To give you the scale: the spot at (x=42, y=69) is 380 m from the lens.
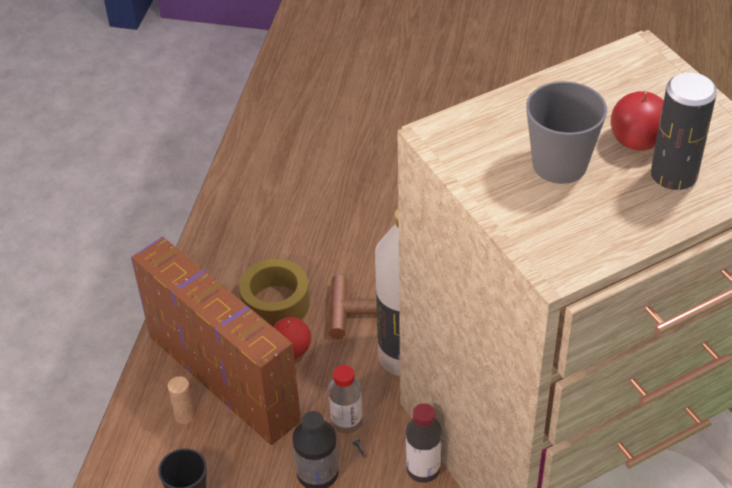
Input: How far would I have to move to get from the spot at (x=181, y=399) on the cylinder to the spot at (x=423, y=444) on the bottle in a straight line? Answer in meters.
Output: 0.37 m
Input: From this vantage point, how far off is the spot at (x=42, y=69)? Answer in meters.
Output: Roughly 3.57 m. The 380 m figure must have the wrong number or unit.
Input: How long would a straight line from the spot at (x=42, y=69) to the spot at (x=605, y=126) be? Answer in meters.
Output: 2.38 m
